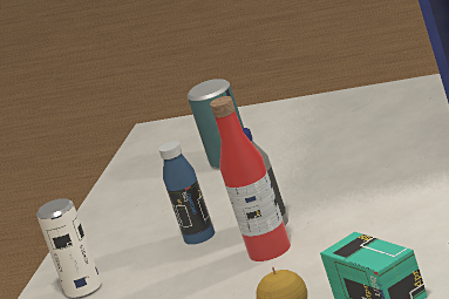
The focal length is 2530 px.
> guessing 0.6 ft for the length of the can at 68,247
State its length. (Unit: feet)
0.5 ft.
